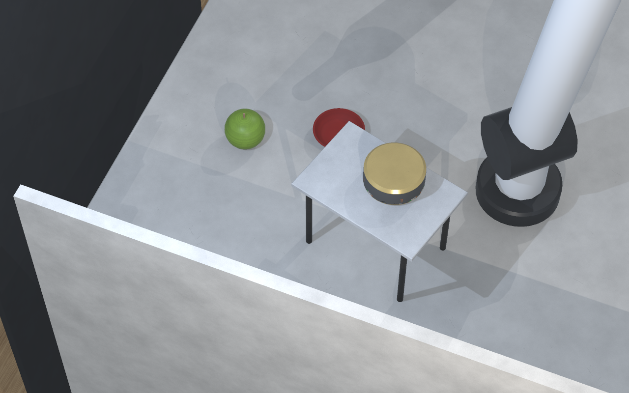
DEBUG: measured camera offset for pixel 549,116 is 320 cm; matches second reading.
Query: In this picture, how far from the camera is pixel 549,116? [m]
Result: 3.2
